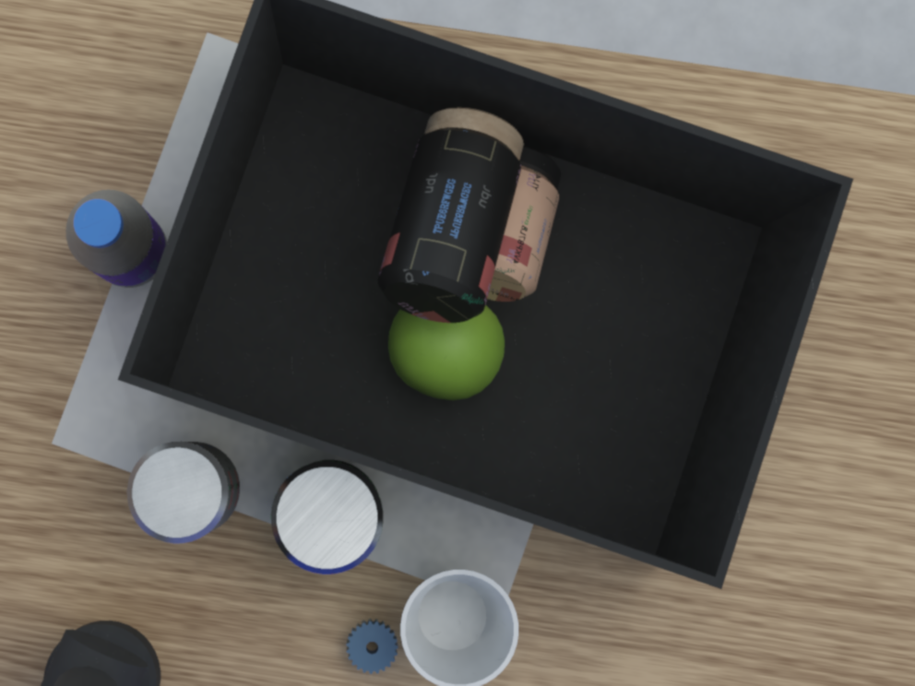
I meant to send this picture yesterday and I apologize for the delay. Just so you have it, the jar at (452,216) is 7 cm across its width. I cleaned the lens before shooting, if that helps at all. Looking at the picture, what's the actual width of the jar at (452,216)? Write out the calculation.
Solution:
Real size ≈ 7.0 cm (given)
So the width is 7.0 cm.
